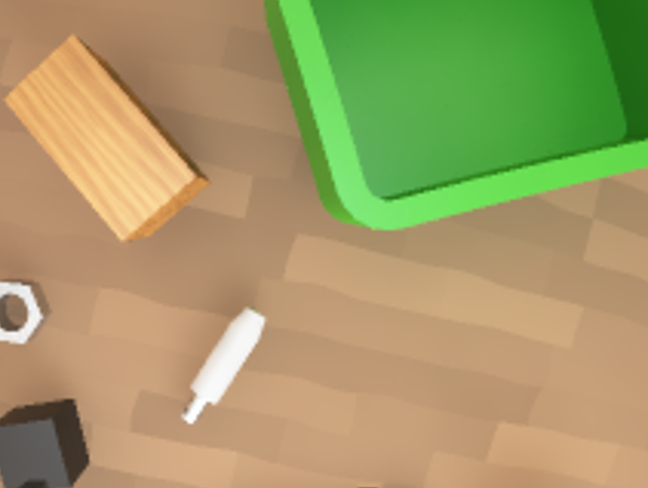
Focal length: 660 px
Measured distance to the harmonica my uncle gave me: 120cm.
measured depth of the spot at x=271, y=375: 21cm
